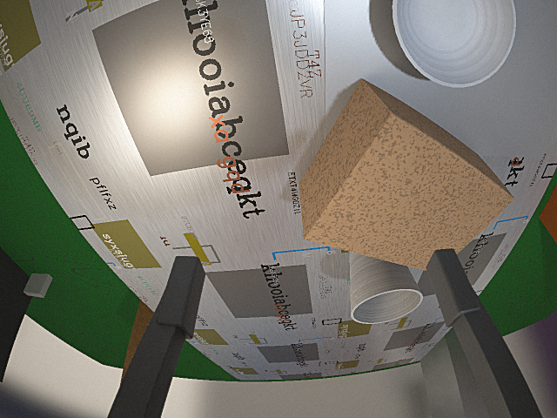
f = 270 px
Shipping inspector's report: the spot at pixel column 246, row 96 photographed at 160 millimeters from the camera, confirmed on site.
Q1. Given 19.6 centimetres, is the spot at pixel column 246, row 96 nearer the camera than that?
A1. yep

